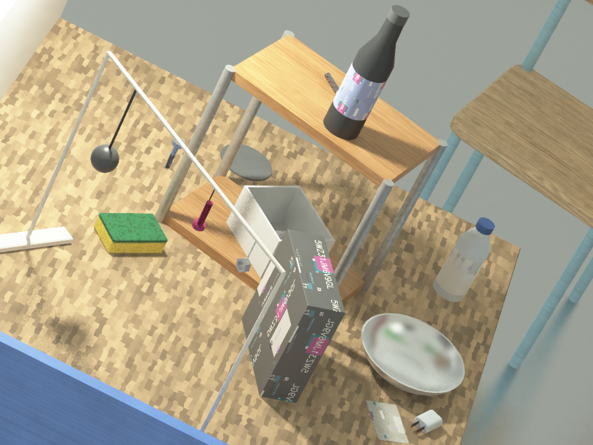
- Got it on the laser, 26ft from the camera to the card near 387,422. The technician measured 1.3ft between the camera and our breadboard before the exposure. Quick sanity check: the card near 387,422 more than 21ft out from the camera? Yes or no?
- yes
